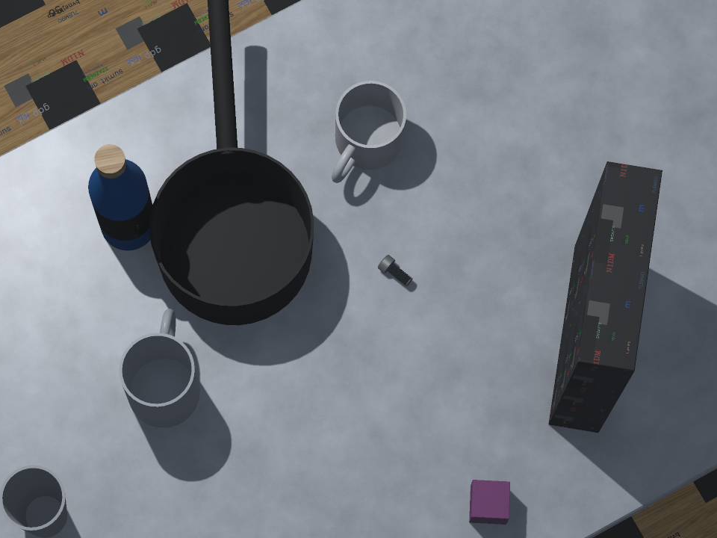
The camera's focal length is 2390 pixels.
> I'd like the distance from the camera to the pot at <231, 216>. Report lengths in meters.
2.56
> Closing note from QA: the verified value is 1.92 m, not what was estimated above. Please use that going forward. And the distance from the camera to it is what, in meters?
1.92
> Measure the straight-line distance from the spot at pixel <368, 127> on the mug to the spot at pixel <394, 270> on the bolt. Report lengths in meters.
0.12
